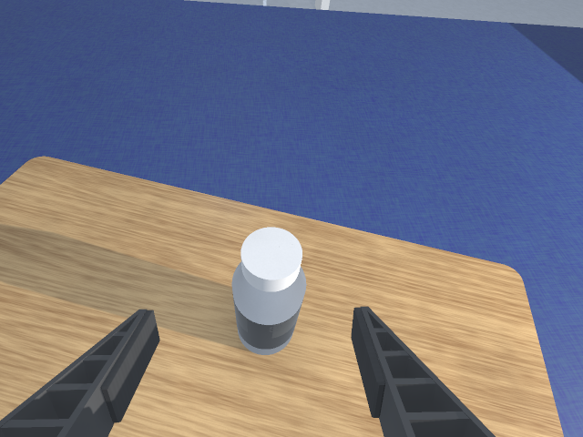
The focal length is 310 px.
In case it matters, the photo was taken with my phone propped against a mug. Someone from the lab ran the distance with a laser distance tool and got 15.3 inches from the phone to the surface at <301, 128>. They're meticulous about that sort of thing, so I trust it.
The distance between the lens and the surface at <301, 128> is 15.3 inches.
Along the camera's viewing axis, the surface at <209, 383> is 8.2 inches out.
